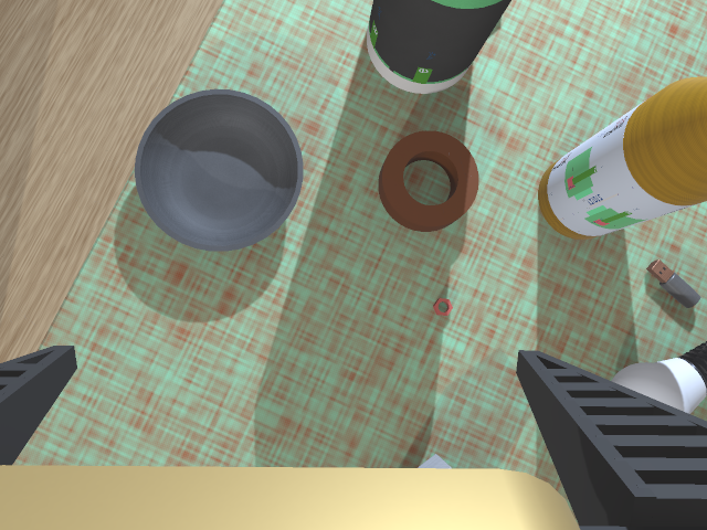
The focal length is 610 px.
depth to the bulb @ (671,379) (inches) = 13.1
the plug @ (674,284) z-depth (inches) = 14.4
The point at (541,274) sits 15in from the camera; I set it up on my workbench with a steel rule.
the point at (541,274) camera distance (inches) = 15
